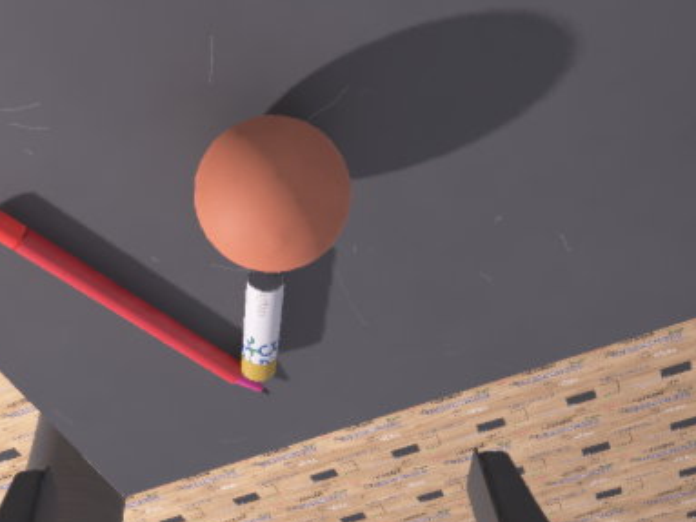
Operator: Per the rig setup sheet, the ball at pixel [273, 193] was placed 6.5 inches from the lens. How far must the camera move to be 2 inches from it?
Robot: 4.5 inches
